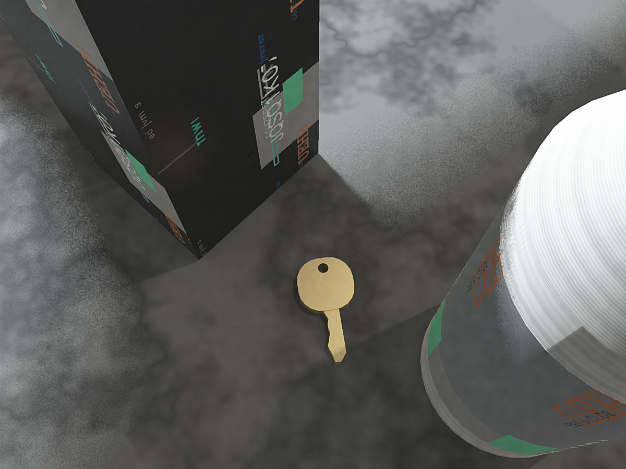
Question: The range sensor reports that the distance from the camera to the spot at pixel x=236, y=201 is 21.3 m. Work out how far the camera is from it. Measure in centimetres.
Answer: About 21.3 centimetres, going by the photo. Is 21.3 m a typo?

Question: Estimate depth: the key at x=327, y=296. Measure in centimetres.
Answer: 21.2 centimetres

